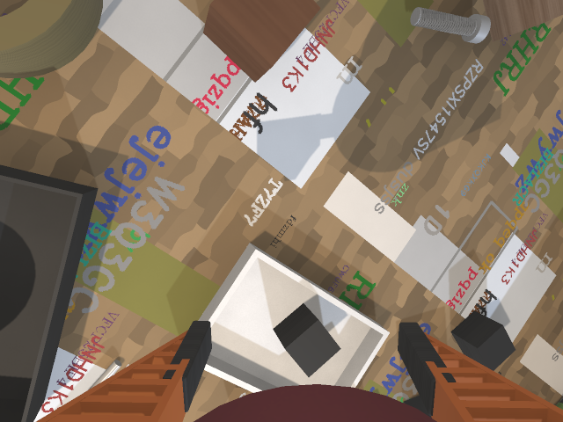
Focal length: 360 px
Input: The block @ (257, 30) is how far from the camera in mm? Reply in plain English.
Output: The block @ (257, 30) has a depth from the camera of 189 millimeters.
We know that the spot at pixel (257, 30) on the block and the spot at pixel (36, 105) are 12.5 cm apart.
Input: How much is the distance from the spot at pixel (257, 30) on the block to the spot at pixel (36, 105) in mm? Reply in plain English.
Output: The distance from the spot at pixel (257, 30) on the block to the spot at pixel (36, 105) is 125 millimeters.
